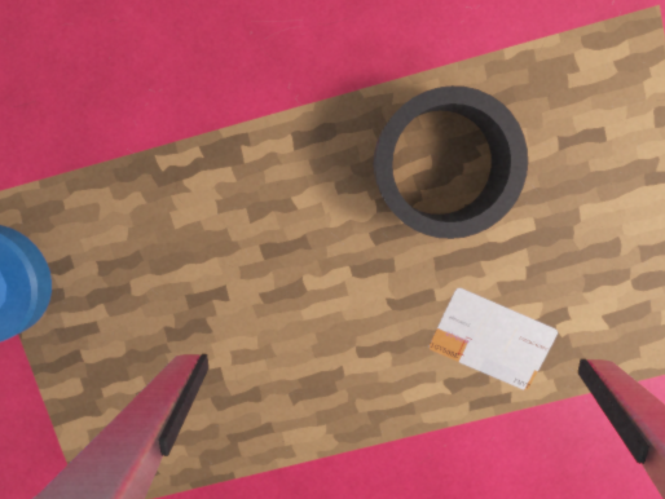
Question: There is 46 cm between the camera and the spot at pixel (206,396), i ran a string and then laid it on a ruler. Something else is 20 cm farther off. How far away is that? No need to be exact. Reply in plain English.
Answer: That would be 66 cm.

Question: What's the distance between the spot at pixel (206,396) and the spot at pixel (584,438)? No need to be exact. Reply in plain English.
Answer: The segment joining the spot at pixel (206,396) and the spot at pixel (584,438) has a length of 35 cm.

